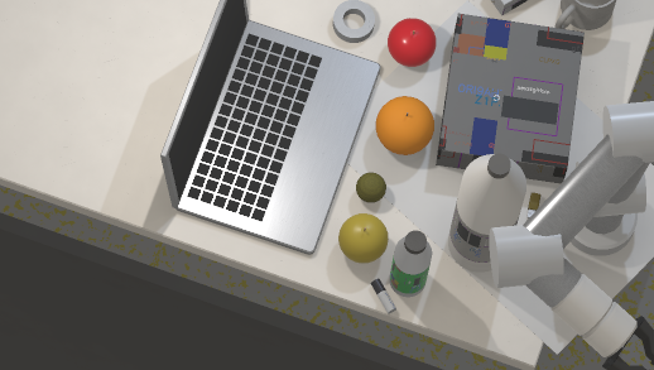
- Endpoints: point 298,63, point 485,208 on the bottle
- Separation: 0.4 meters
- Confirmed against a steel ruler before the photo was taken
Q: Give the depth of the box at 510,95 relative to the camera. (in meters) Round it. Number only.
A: 4.6
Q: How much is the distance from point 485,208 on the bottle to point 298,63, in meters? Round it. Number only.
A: 0.4
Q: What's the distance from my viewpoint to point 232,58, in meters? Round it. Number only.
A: 4.7
